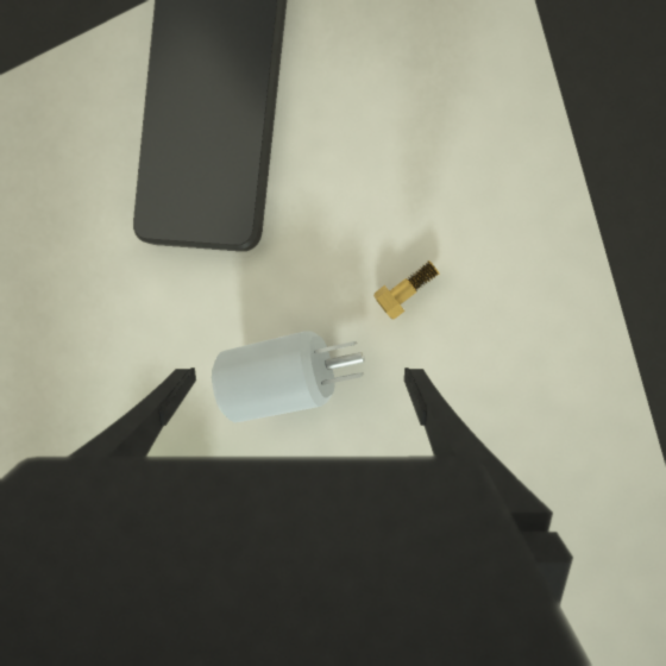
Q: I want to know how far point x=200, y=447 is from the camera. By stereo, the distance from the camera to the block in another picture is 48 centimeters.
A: ~20.4 centimeters.
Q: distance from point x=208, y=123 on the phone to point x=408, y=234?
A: ~10.9 centimeters.
